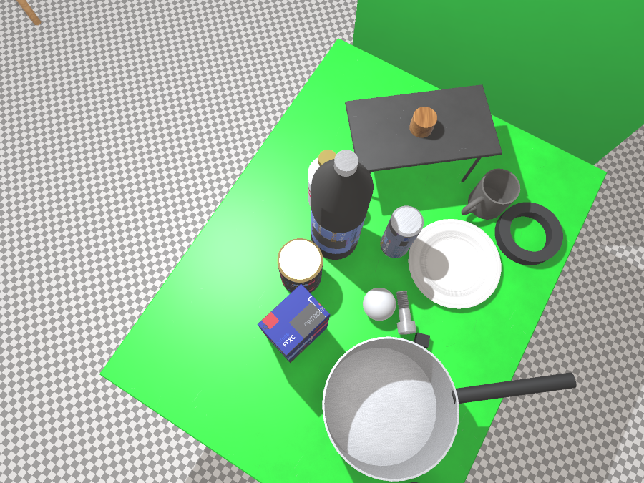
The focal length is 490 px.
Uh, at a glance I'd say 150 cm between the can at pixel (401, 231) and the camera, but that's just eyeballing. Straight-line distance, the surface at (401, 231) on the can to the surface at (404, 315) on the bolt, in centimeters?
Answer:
16
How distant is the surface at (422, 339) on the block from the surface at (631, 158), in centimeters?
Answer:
141.2
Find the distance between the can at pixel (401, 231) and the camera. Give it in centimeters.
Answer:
77.8
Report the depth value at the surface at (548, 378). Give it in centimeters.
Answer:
71.1
